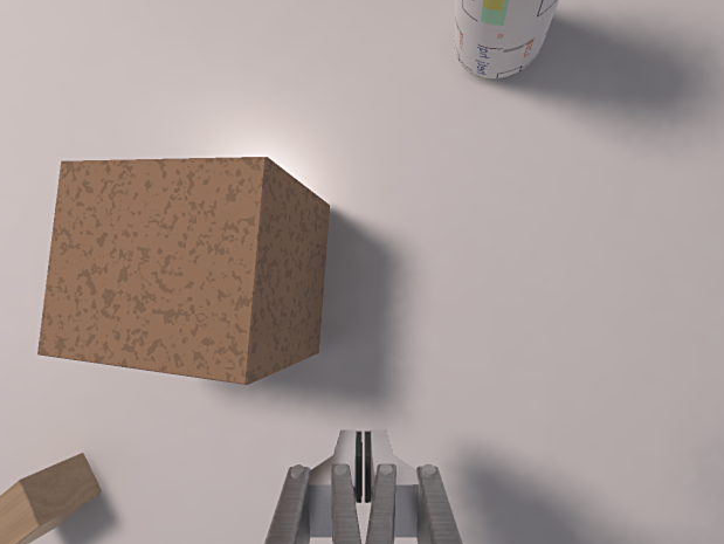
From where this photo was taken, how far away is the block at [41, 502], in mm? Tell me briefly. The depth is 238mm.
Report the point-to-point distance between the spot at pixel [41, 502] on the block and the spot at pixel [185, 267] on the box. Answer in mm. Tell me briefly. 217mm
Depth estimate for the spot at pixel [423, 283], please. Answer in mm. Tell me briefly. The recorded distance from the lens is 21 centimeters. According to the information above, 210mm.
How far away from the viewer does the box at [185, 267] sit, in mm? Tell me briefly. The camera is 152mm from the box at [185, 267].
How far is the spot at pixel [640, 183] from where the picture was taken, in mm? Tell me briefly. It's 187mm away.
